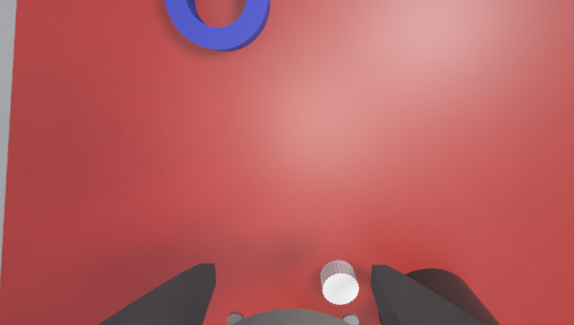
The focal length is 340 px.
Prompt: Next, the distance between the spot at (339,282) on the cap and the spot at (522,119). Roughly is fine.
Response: 0.16 m

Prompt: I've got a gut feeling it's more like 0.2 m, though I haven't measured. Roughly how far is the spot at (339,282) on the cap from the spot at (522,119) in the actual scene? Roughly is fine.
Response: 0.16 m

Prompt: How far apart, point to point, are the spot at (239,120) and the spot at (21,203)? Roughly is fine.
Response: 0.16 m

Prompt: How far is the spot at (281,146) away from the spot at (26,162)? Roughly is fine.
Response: 0.17 m

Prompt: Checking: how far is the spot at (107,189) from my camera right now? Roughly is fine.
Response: 0.22 m

